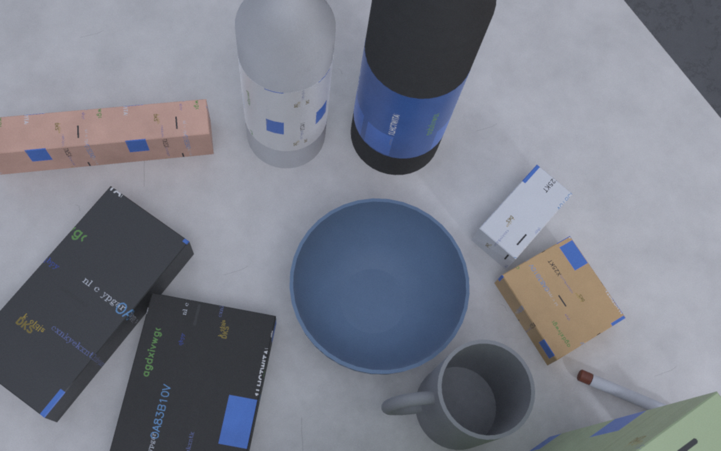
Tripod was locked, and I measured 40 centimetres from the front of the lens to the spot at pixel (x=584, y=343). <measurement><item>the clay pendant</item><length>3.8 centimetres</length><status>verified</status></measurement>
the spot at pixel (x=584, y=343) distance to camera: 40 centimetres
